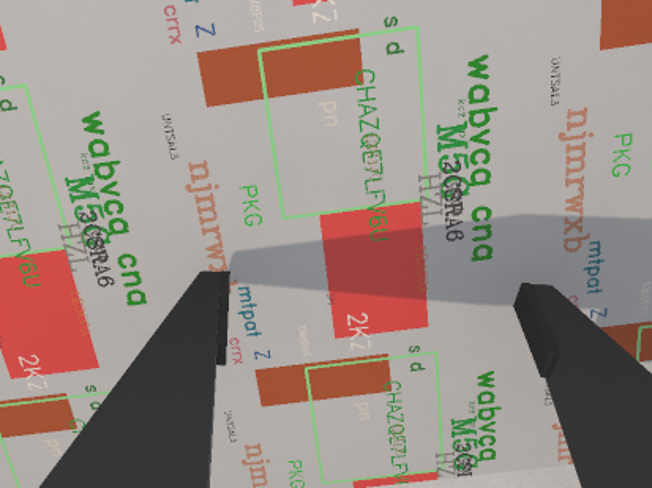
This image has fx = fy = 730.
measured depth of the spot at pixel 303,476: 0.157 m.
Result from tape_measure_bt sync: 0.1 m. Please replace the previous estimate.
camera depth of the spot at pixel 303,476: 0.1 m.
